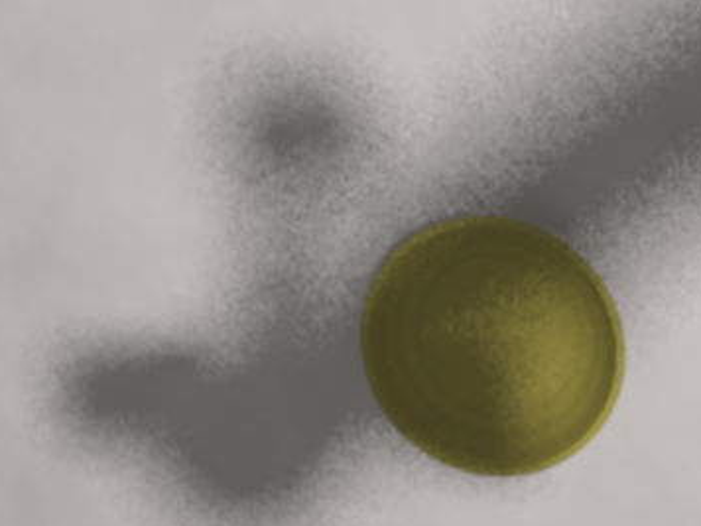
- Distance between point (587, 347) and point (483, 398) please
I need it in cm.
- Around 4.6 centimeters
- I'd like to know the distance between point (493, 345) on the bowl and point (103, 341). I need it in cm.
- Around 16.9 centimeters
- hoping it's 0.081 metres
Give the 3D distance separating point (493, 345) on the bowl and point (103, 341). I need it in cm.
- Around 16.9 centimeters
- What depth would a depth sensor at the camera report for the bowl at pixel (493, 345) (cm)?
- Around 32.7 centimeters
